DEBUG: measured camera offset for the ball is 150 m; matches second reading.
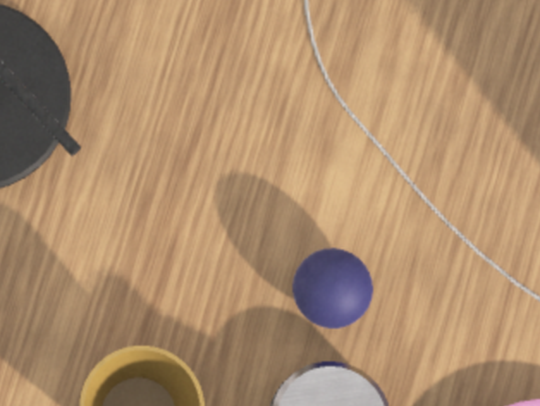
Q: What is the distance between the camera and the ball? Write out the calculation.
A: 150 m can't be right, so I'll go by the picture.
Actual size: about 5.5 cm
Endpoints: (304, 259), (360, 315)
Apparent size = sqrt((360 - 304)^2 + (315 - 259)^2) = 79 px
Focal length: about 2120 px
Depth = focal length * actual size / apparent size = 2120 * 5.5 / 79 = 147.6 cm
